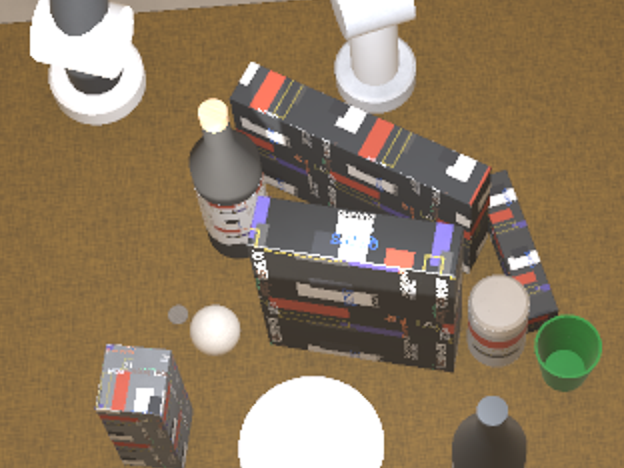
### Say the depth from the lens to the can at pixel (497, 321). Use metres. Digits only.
2.1

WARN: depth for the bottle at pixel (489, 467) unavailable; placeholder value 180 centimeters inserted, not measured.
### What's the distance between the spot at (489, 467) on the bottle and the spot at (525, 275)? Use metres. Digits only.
0.32

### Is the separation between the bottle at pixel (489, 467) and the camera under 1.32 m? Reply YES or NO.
NO

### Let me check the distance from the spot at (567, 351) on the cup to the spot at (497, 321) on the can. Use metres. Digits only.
0.14

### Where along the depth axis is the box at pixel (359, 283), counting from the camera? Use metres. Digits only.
2

